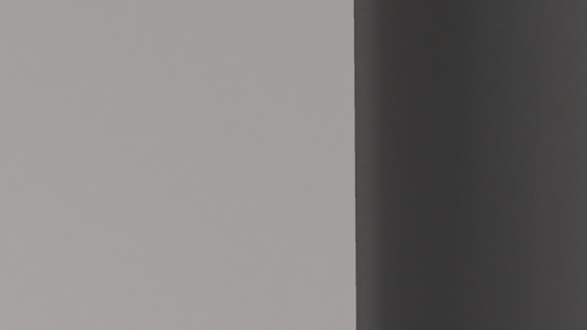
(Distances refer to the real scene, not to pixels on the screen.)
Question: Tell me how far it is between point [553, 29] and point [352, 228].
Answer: approx. 212.4cm

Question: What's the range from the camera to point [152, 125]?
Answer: approx. 263.8cm

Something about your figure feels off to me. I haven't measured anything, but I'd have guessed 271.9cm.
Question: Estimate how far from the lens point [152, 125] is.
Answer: approx. 263.8cm

